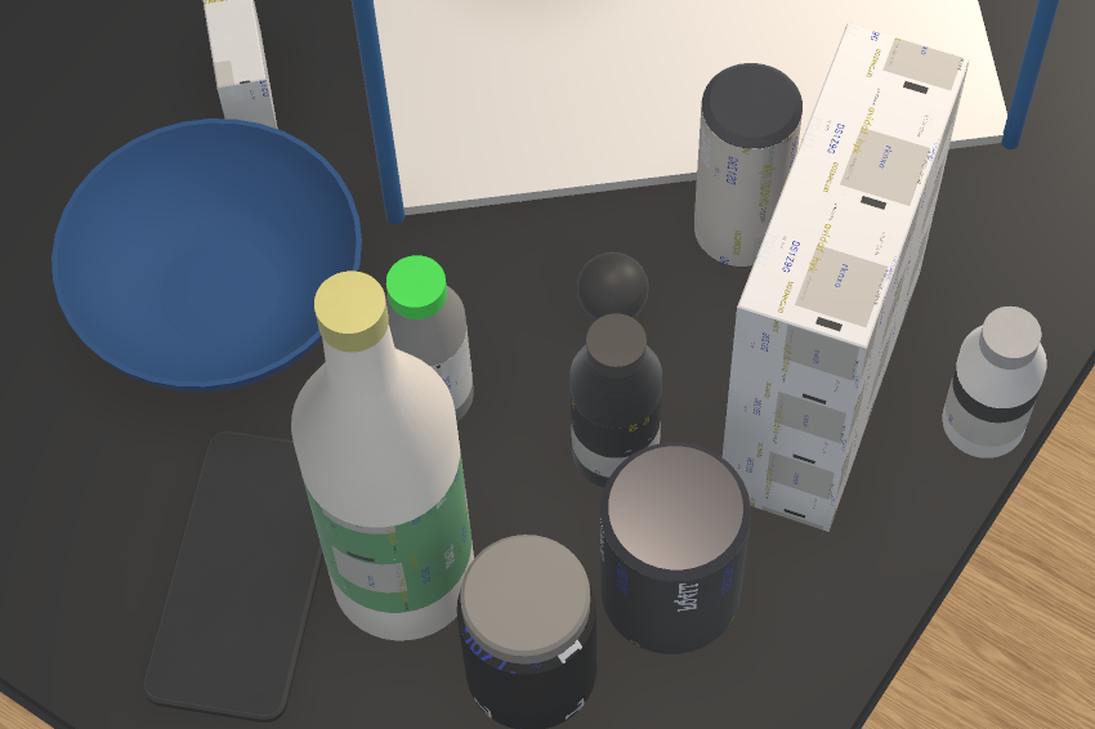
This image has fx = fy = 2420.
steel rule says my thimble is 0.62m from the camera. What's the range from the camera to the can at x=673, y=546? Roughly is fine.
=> about 1.17m
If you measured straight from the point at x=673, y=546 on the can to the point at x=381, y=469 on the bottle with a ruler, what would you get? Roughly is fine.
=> about 0.16m
